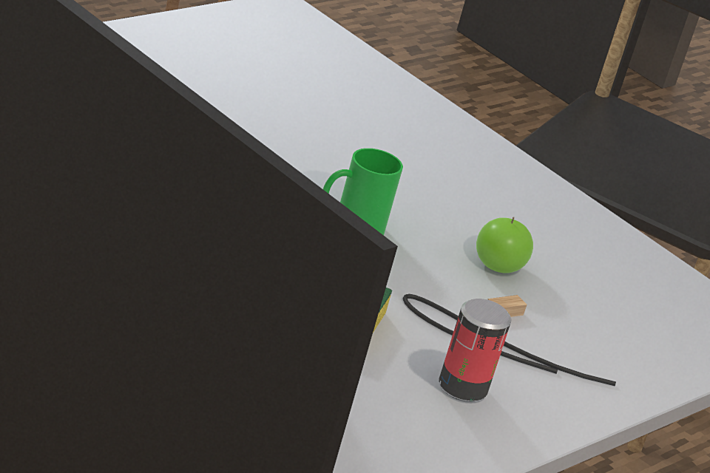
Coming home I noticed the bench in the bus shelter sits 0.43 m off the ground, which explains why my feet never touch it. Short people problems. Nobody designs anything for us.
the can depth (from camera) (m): 2.6
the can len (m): 0.13
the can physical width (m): 0.06
